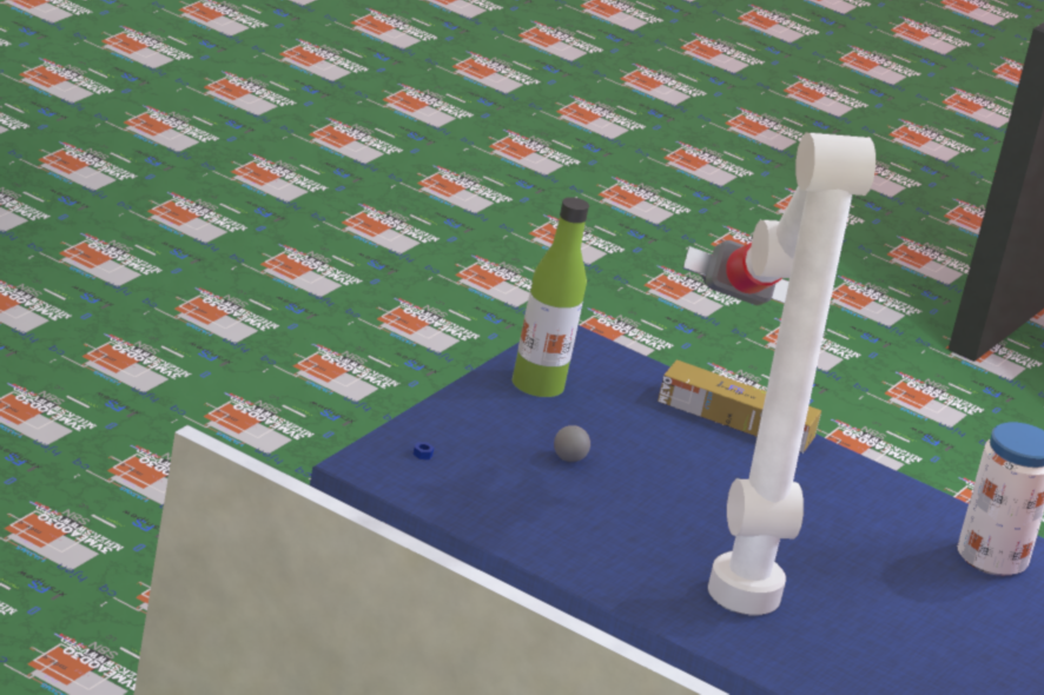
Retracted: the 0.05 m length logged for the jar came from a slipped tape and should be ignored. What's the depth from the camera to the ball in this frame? It's about 3.89 m away.
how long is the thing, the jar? Estimated 0.17 m.
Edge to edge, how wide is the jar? roughly 0.08 m
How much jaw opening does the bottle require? I'd estimate 0.06 m.
